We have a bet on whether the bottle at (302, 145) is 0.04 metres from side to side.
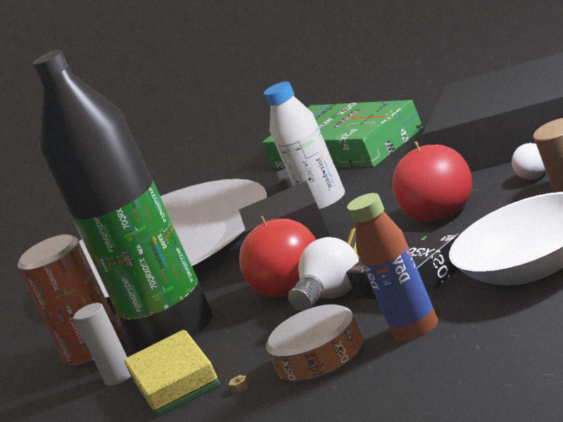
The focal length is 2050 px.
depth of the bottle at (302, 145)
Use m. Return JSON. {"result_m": 2.2}
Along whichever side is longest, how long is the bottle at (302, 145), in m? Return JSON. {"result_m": 0.14}
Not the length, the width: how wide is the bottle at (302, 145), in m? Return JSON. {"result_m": 0.05}
